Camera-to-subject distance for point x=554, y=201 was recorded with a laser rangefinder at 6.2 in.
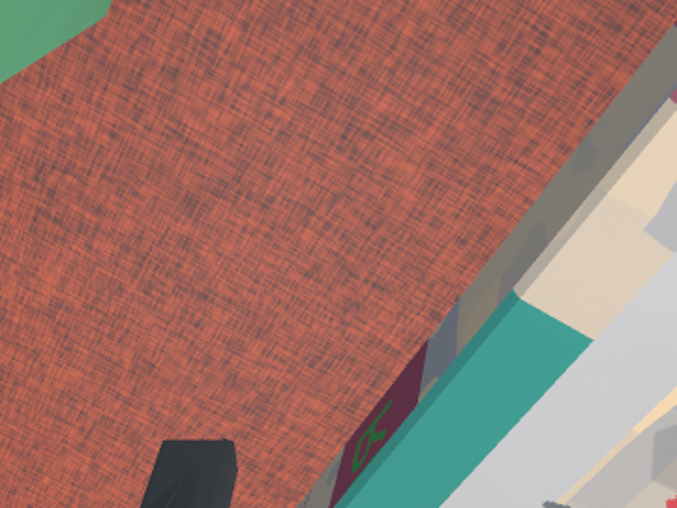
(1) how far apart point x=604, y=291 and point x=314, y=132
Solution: 25 in
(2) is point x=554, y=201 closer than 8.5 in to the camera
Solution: yep
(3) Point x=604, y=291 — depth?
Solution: 5.9 in
